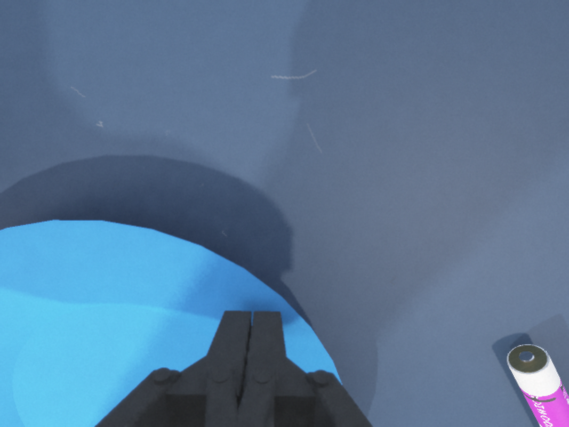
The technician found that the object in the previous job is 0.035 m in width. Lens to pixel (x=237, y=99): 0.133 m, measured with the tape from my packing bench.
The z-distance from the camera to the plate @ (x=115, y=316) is 0.159 m.
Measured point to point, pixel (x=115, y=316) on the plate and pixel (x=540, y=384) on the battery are 0.181 m apart.
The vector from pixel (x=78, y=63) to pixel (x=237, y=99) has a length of 0.058 m.
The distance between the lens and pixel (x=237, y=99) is 0.133 m.
